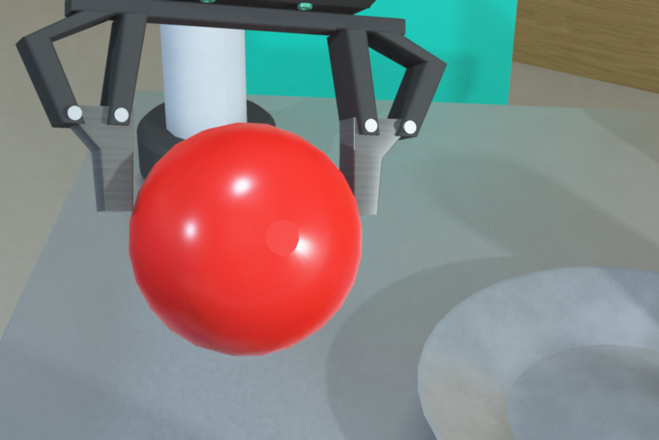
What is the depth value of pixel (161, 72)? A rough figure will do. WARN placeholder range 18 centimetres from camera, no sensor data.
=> Roughly 311 centimetres.
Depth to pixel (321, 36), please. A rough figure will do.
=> Roughly 207 centimetres.
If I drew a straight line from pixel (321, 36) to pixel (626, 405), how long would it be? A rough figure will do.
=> Roughly 146 centimetres.
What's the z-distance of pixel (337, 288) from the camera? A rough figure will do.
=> Roughly 43 centimetres.
